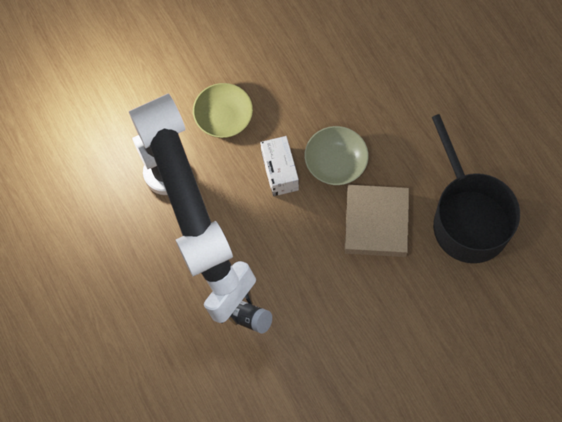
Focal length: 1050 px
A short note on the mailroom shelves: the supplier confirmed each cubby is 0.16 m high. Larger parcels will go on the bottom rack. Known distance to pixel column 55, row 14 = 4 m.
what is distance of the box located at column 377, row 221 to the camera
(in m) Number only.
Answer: 3.6
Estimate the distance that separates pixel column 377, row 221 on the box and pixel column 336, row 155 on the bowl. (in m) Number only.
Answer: 0.3
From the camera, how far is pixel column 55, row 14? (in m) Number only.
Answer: 4
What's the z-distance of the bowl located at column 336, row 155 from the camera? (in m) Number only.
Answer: 3.8
